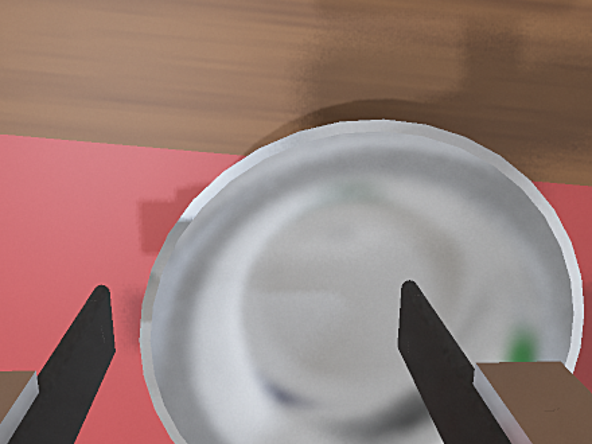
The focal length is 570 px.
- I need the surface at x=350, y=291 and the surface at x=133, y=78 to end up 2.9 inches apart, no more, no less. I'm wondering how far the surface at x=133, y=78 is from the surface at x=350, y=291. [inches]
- 3.7 inches
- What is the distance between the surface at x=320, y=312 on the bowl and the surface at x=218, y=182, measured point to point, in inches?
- 2.5 inches
